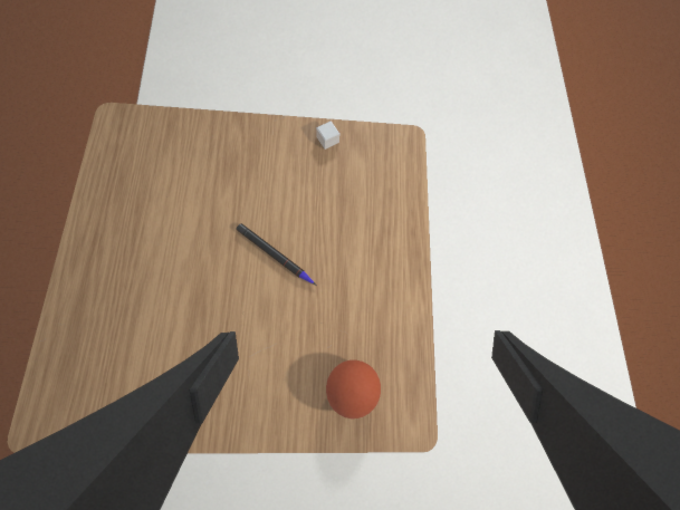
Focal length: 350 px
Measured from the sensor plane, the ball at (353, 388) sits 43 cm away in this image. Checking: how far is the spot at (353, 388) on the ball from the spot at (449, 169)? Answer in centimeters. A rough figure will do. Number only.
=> 40
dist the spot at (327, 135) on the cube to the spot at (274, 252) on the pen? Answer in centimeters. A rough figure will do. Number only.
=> 21
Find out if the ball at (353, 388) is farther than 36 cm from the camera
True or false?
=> True
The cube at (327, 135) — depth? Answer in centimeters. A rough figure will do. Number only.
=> 57
